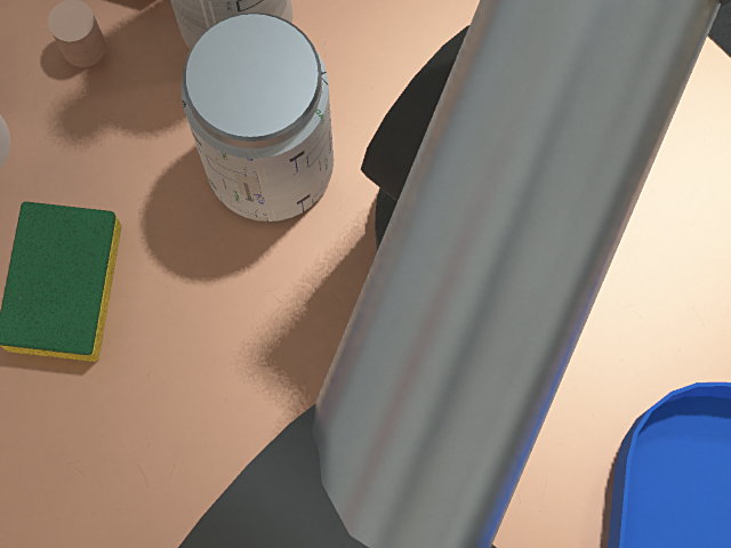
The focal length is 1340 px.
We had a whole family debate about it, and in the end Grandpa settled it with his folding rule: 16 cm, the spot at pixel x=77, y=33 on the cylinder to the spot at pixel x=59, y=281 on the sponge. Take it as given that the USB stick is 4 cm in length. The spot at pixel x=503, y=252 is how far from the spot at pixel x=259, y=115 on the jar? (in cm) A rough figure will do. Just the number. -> 30
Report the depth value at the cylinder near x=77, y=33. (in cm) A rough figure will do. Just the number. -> 86
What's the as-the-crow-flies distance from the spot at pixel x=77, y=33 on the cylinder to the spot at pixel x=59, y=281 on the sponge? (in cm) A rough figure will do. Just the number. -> 16
